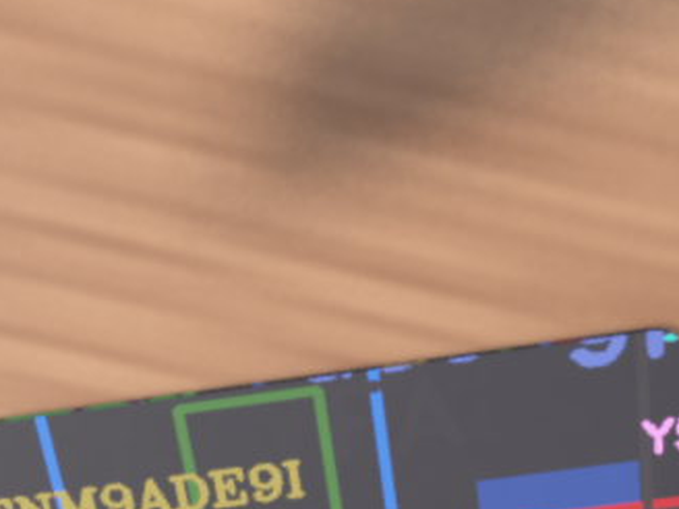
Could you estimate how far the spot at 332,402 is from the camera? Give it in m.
0.139
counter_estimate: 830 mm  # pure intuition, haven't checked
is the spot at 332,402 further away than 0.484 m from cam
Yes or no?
No
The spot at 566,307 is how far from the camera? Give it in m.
0.137
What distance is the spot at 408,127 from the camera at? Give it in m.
0.129
